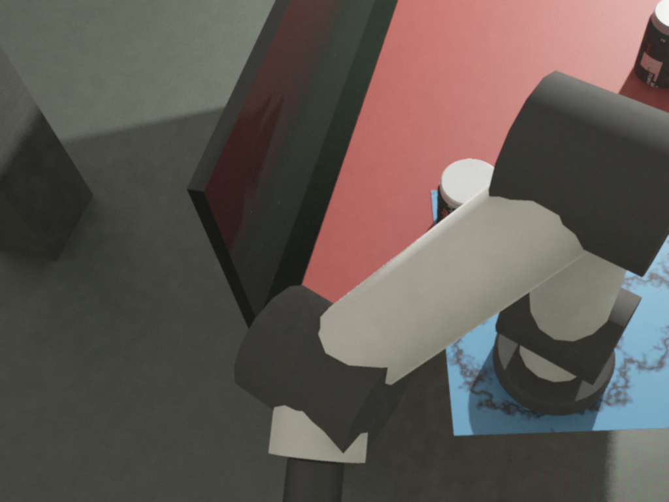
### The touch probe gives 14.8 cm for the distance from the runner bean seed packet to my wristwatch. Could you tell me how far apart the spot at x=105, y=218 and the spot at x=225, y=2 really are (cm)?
roughly 93 cm

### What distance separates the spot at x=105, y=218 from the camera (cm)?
roughly 200.7 cm

